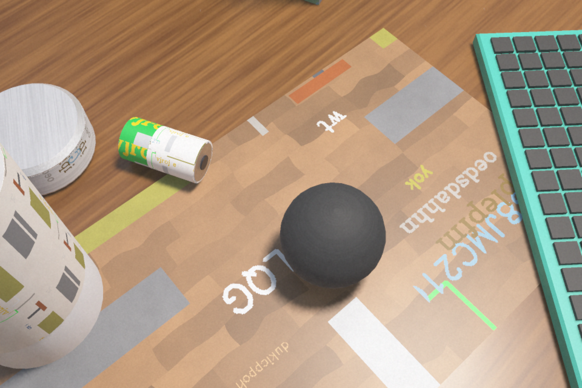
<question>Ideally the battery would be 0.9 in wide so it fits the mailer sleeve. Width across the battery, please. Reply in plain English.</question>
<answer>Looks like 1.3 in.</answer>
